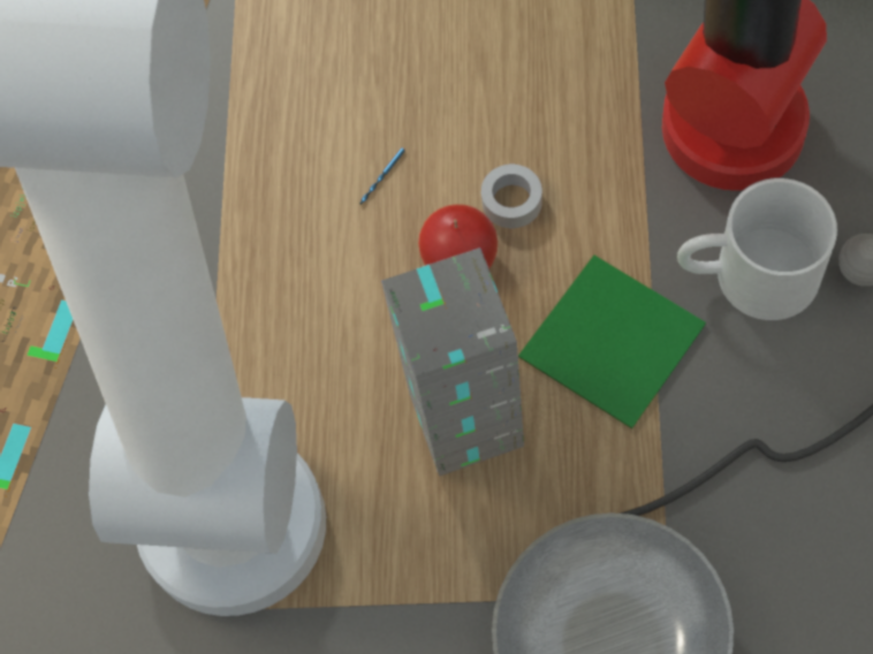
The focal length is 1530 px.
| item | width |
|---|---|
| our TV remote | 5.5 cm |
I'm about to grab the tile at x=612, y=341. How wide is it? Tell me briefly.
Around 10.7 cm across.

